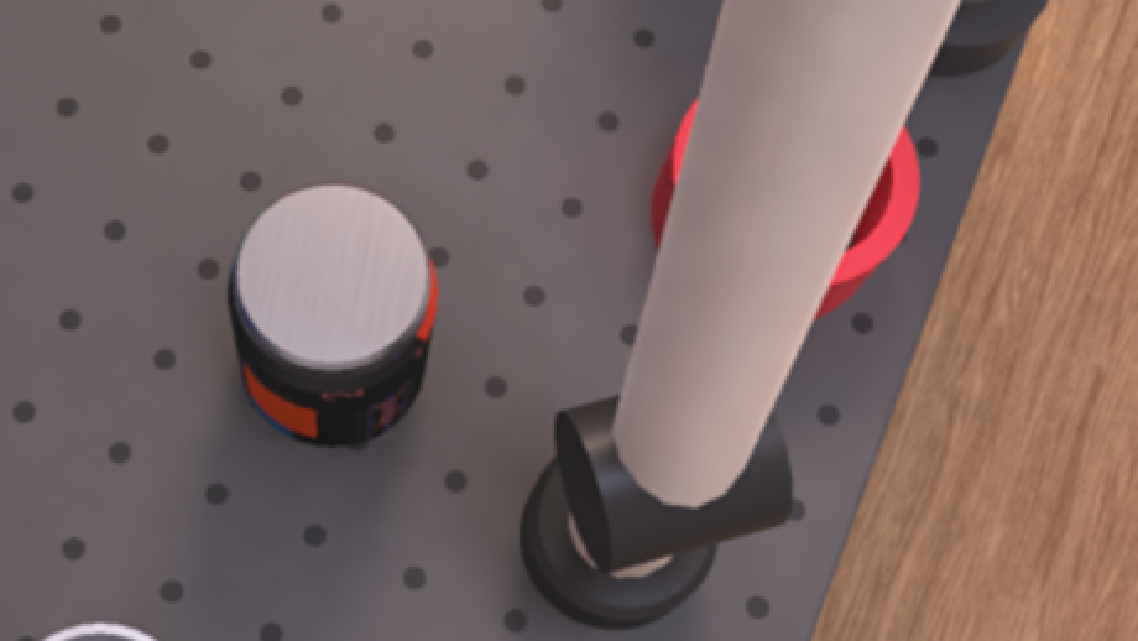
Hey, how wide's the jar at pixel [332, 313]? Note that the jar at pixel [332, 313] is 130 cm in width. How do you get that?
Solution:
130 cm can't be right, so I'll go by the picture.
Distance from the camera ≈ 56.9 cm
Edge pixels: (231, 315), (434, 315)
Size in pixels = 434 − 231 = 203 px
Focal length ≈ 1620 px
Actual size = distance from the camera × size in pixels / focal length = 56.9 × 203 / 1620 = 7.1 cm
